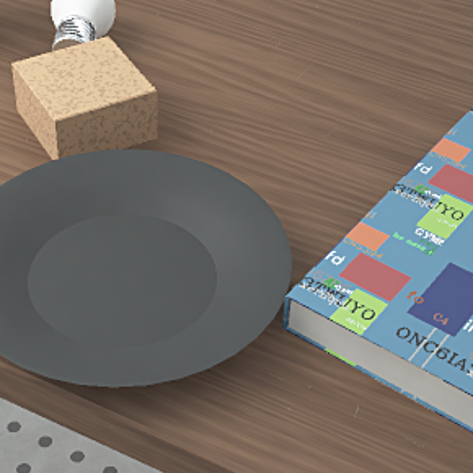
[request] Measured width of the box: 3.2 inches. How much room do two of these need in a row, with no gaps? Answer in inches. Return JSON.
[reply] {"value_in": 6.4}
